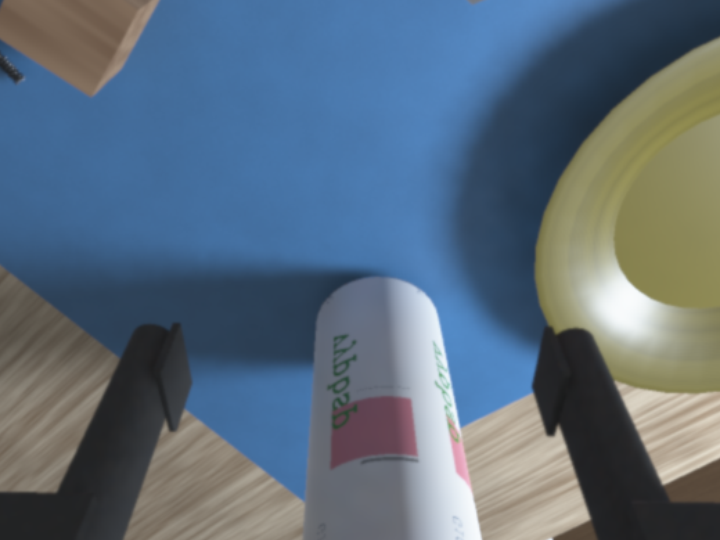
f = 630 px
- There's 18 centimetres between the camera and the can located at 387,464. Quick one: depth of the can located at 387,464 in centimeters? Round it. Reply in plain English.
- The camera is separated from the can located at 387,464 by 18 centimetres.
